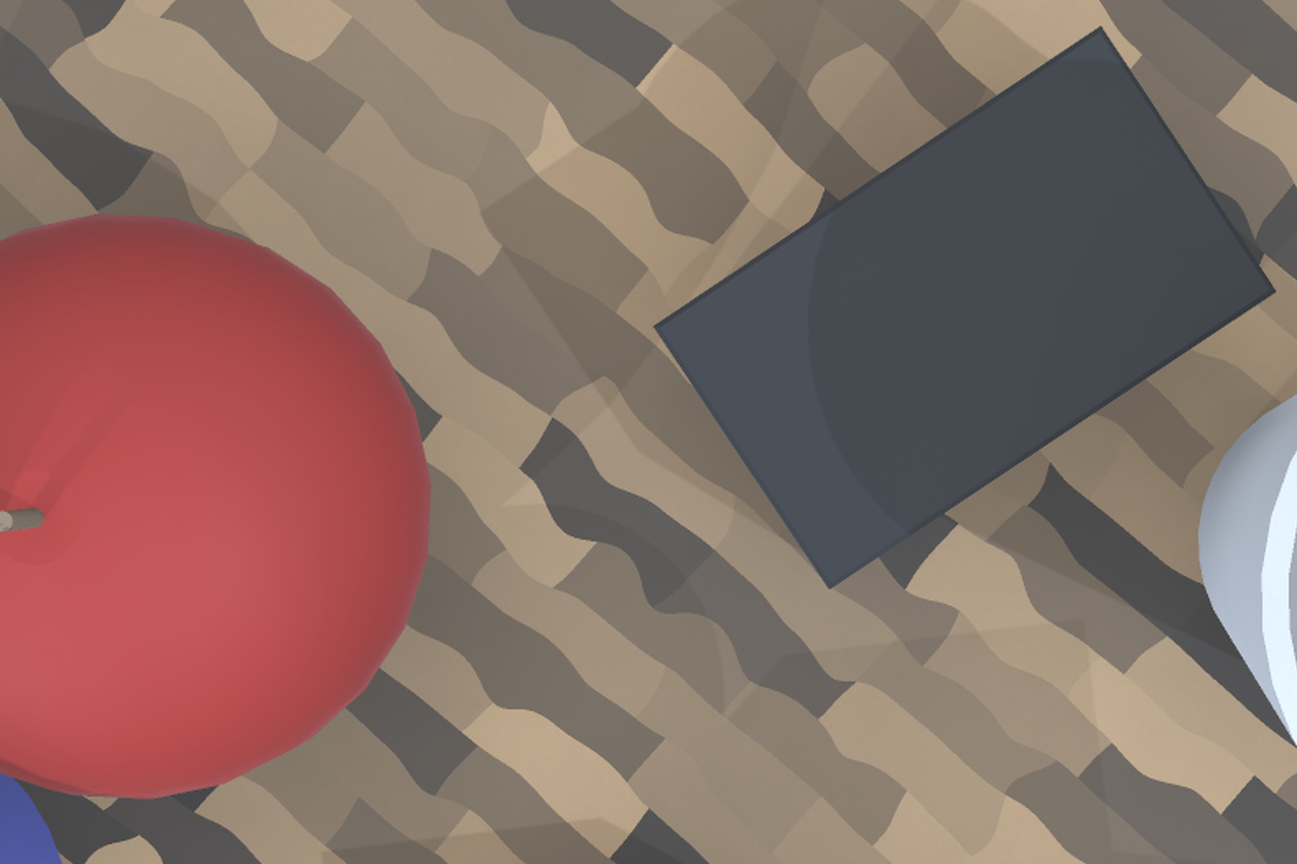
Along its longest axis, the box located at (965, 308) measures 8 centimeters.
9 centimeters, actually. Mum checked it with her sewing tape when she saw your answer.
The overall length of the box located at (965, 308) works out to 9 centimeters.
